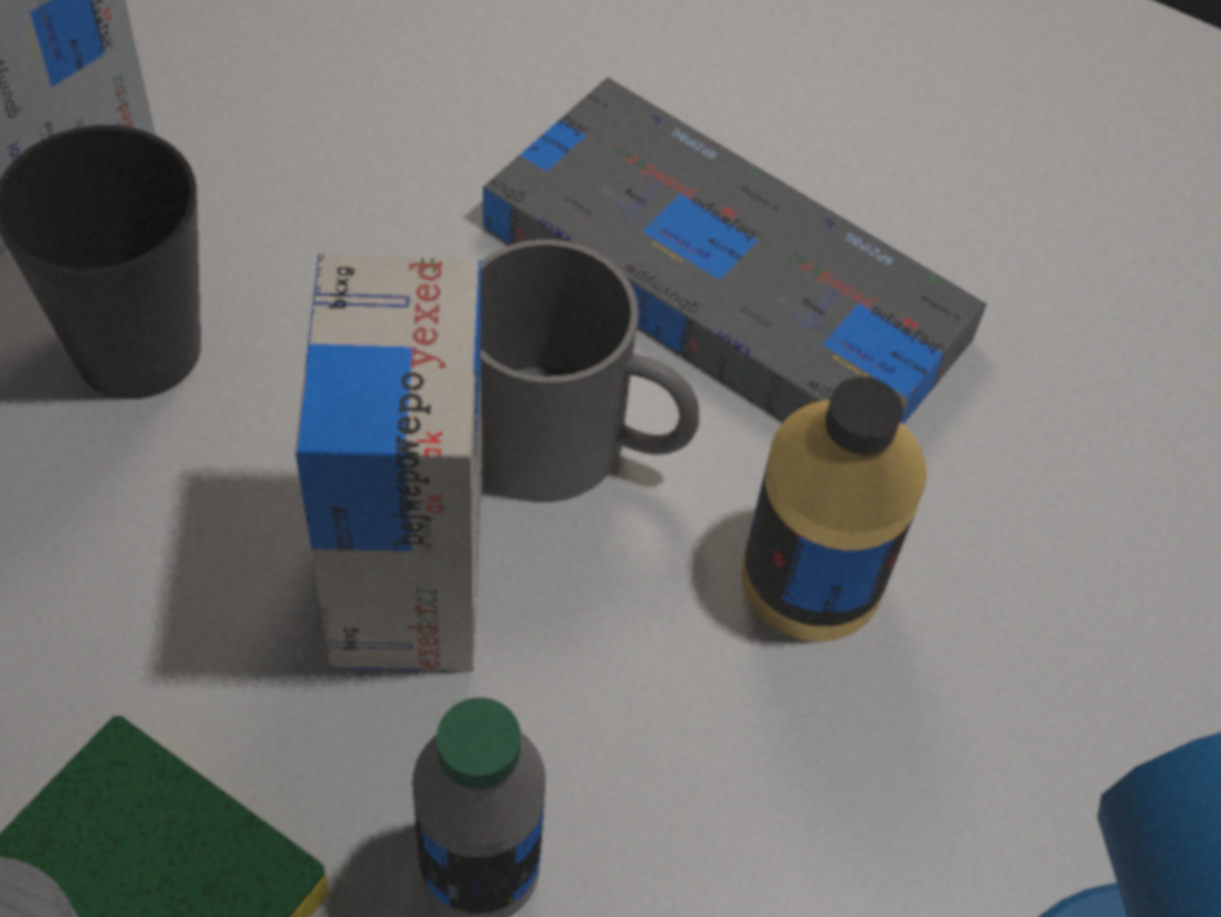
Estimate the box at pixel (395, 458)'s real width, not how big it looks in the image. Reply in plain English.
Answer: The span of the box at pixel (395, 458) from edge to edge is 67 mm.
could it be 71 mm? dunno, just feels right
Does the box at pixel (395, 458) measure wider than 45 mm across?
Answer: yes
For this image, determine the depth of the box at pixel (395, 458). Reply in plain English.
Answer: The scene depth at the box at pixel (395, 458) is 629 mm.
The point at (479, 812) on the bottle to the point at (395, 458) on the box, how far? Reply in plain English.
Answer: A straight line from the point at (479, 812) on the bottle to the point at (395, 458) on the box would be 132 mm long.
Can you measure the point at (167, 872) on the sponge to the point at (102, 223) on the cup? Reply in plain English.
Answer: Measured in 3D, the distance from the point at (167, 872) on the sponge to the point at (102, 223) on the cup is 318 mm.
